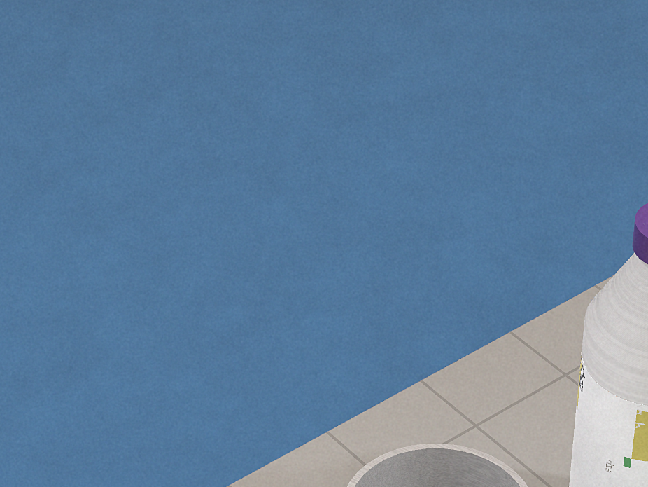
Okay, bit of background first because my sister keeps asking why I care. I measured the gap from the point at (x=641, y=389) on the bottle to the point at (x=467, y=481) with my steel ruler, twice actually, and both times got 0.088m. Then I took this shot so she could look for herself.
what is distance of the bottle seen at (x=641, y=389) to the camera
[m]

0.96

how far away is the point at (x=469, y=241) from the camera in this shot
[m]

2.208

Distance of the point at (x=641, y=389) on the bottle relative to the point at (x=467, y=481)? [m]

0.088

